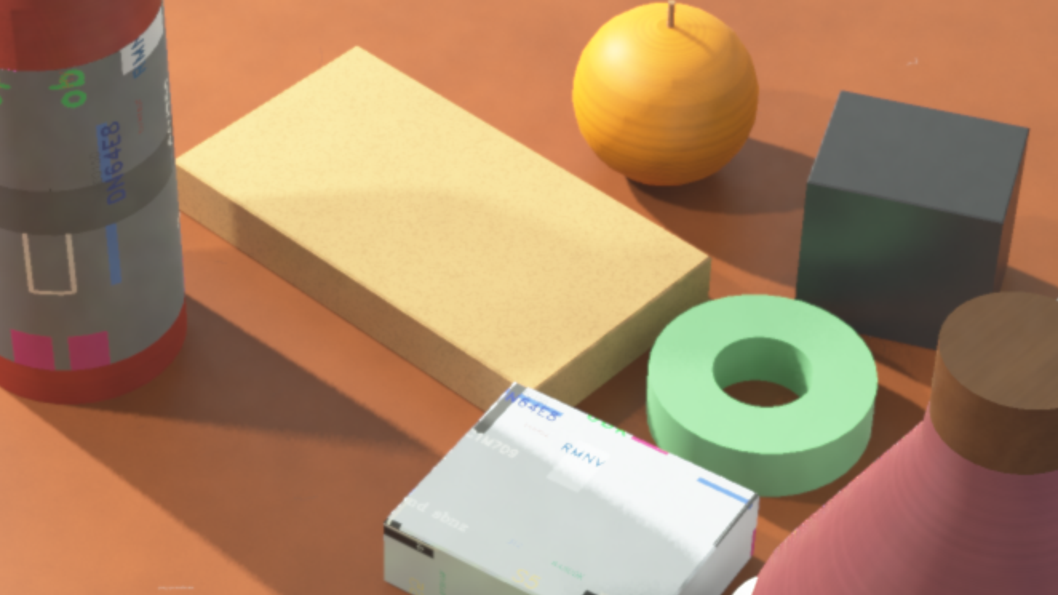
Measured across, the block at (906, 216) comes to 0.066 m.
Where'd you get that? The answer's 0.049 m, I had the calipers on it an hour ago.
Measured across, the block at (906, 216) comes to 0.049 m.
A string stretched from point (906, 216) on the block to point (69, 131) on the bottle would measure 0.196 m.
